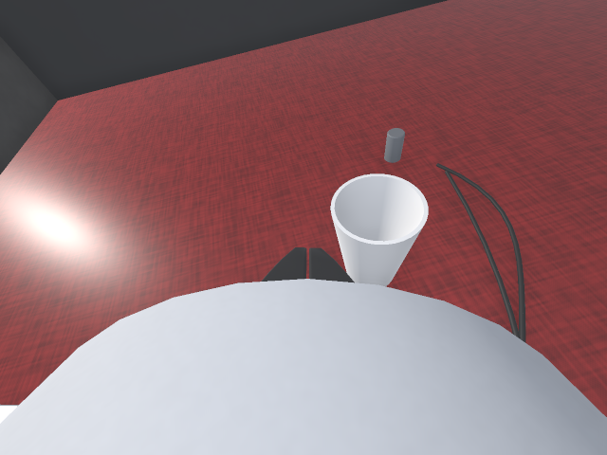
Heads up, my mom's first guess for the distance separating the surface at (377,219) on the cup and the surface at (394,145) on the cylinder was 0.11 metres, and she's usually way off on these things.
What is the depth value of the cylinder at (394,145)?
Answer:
0.342 metres
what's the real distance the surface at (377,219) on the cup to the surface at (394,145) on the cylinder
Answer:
0.145 metres
